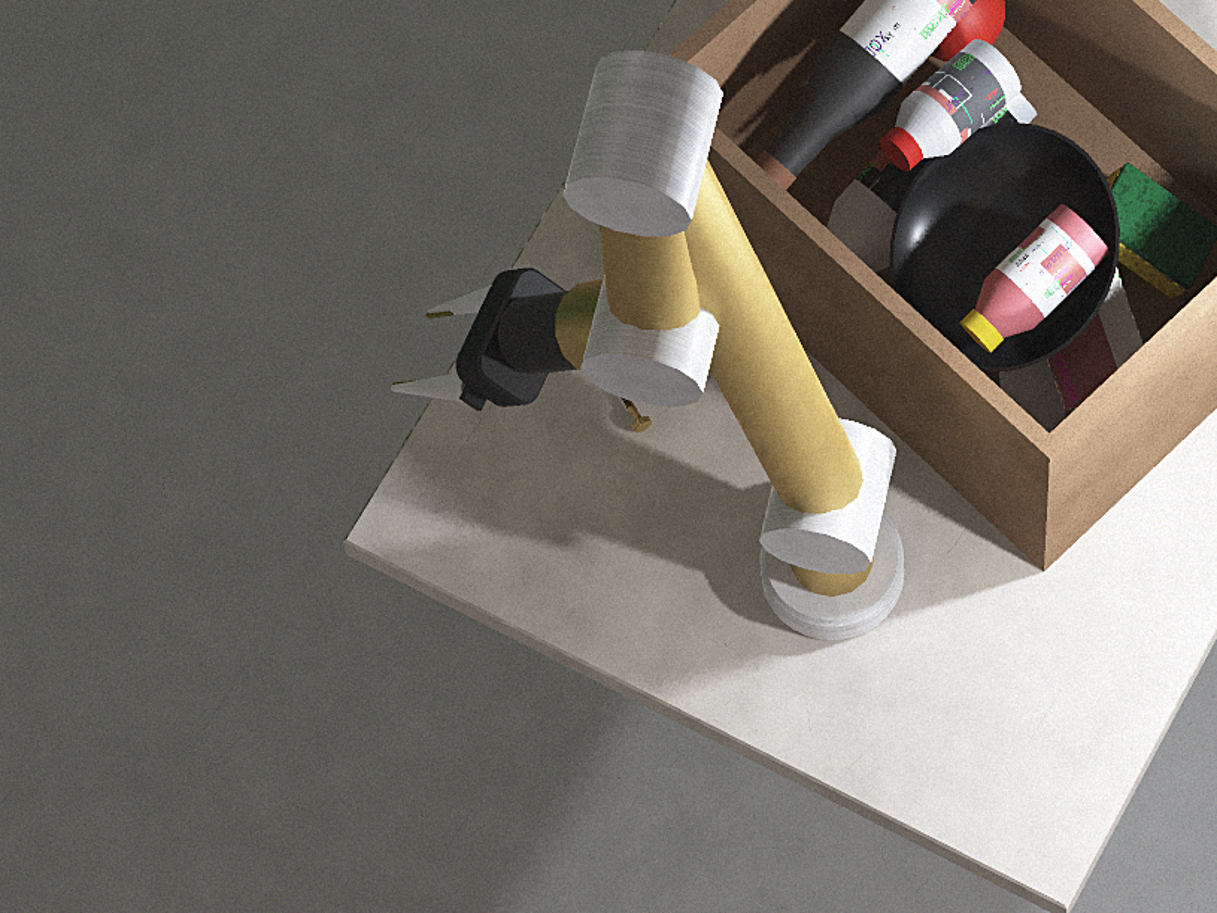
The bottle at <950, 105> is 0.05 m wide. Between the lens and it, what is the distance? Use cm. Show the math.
True span = 5.0 cm (given)
Opposite edges: (924, 82), (970, 135)
Apparent span = √((970 − 924)² + (135 − 82)²) = 70 px
Focal length ≈ 5090 px
Distance from the camera = focal length × true span ÷ apparent span = 5090 × 5.0 ÷ 70 = 363.6 cm
